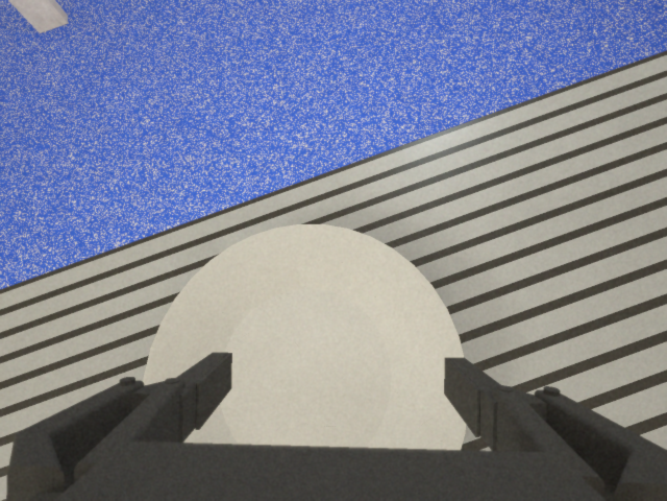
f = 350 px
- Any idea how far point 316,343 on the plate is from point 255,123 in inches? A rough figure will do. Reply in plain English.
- From point 316,343 on the plate to point 255,123 it is 50 inches.
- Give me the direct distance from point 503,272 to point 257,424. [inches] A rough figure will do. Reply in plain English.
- Measured point to point, point 503,272 and point 257,424 are 8 inches apart.
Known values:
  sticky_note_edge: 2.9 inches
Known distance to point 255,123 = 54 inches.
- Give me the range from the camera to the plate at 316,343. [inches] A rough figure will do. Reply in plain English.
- The range from the camera to the plate at 316,343 is 10 inches.
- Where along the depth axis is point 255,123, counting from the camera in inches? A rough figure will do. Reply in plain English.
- Point 255,123 sits 54 inches from the camera.
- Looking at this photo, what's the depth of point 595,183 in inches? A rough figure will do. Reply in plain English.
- The scene depth at point 595,183 is 11 inches.
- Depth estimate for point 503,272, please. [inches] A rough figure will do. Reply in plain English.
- In camera coordinates, point 503,272 has a depth of 11 inches.
